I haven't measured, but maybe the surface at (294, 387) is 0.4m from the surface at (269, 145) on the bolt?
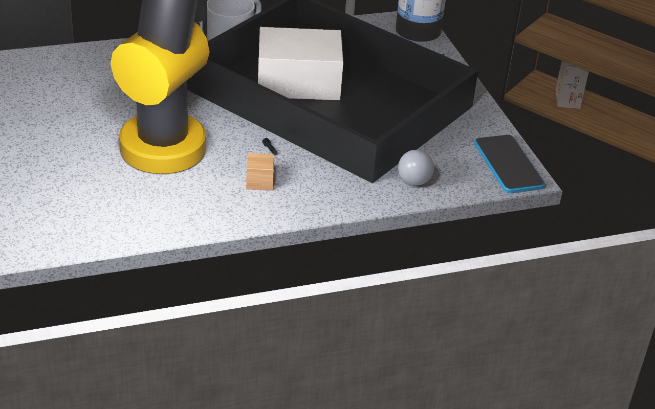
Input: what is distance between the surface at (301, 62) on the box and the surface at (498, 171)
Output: 0.4m
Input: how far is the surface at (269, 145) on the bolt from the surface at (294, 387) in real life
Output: 0.5m
